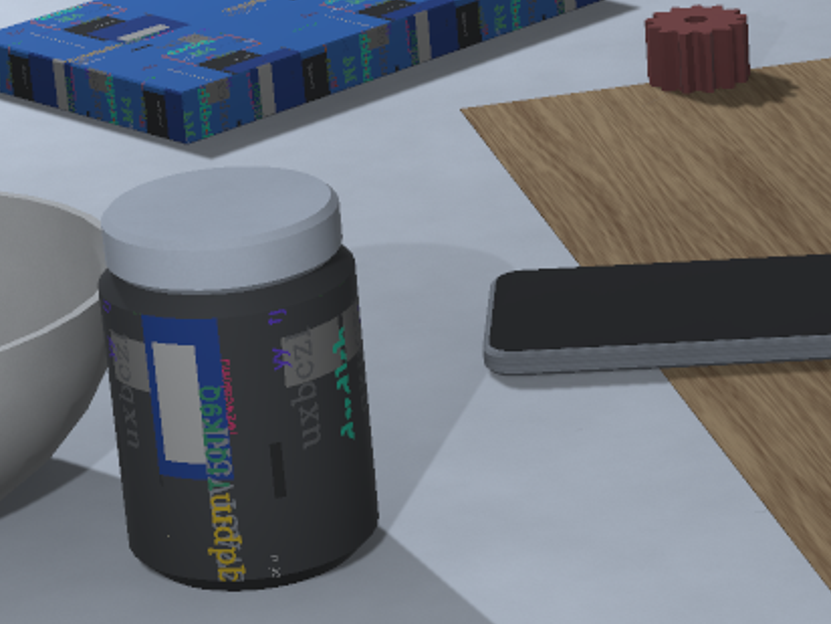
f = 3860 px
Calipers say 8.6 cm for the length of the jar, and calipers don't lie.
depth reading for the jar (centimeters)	75.6
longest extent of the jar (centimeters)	8.6
